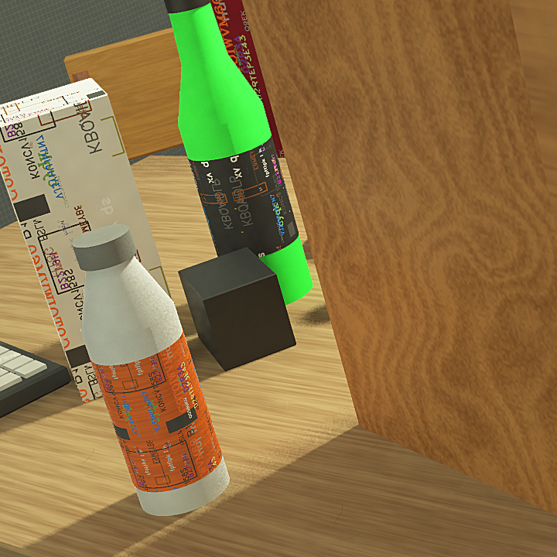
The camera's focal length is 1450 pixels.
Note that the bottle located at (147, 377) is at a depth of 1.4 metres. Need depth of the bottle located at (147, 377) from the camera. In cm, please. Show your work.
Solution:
Distance from the camera = 140.0 cm (given)
So the depth is 140.0 cm.
